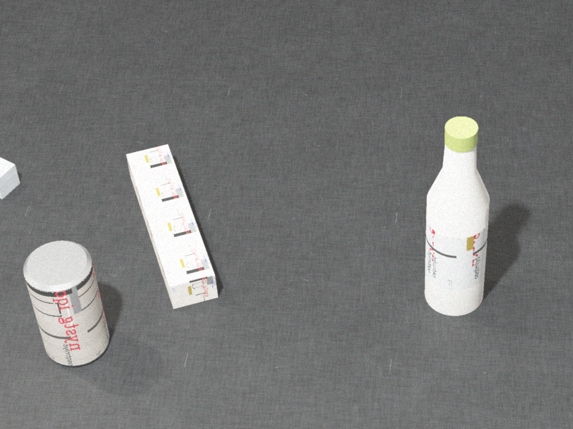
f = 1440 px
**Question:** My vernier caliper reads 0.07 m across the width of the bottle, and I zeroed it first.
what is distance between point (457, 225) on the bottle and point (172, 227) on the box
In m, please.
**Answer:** About 0.38 m.

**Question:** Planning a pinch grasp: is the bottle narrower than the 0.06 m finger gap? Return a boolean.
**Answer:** False

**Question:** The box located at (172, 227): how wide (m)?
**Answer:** About 0.06 m.

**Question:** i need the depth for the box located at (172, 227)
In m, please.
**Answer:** About 1.8 m.

